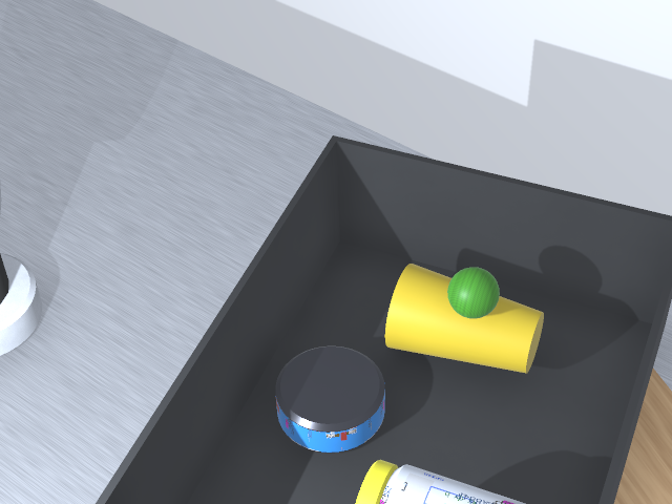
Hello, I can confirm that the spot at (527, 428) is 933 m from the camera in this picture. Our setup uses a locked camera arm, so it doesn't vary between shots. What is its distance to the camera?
I think there's been a mix-up: it looks like 933mm, not 933 m.
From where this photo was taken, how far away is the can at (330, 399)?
Roughly 915mm
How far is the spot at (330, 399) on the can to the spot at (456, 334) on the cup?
Roughly 112mm
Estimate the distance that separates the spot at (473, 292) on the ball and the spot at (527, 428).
Roughly 121mm
